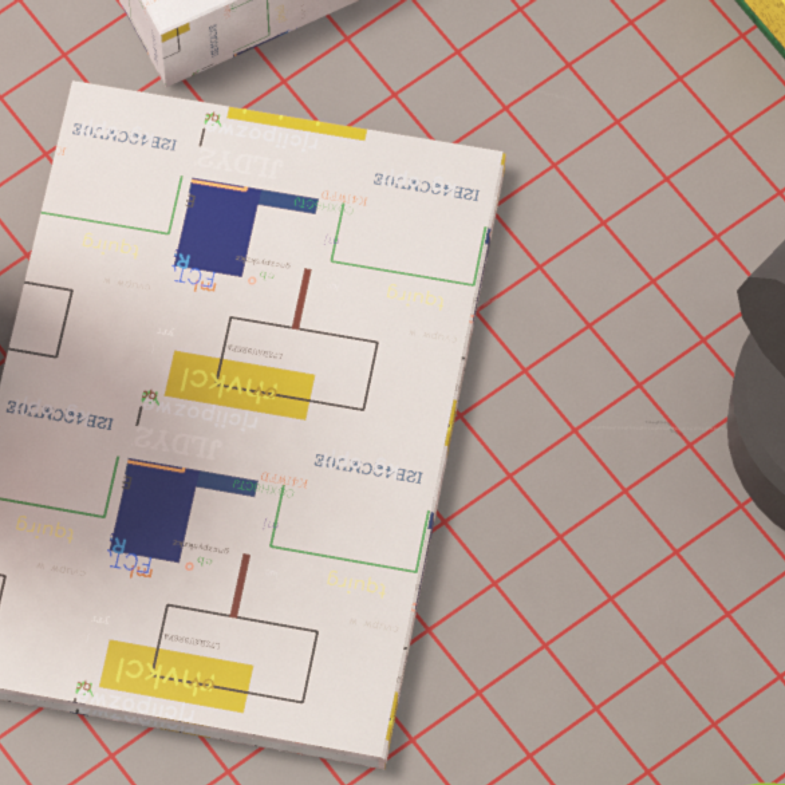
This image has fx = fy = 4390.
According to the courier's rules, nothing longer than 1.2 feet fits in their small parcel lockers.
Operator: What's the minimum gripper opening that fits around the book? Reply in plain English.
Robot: The book measures 0.5 feet across.
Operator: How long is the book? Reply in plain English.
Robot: The span of the book along its longest direction is 0.7 feet.
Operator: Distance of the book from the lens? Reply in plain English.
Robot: The distance from the camera to the book is 4.6 feet.
